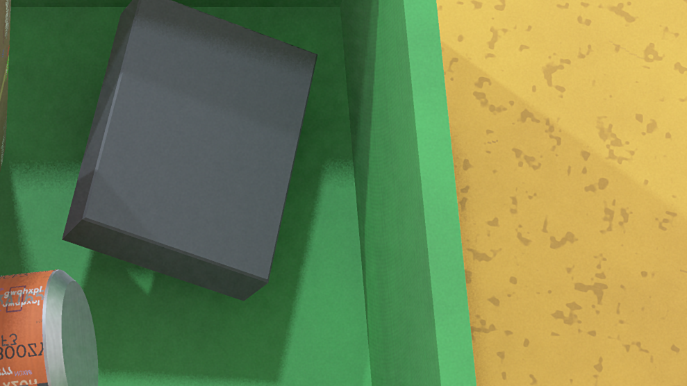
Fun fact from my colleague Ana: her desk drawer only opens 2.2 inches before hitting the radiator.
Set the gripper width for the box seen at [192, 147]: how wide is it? 2.8 inches
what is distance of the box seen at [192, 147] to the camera 32.1 inches
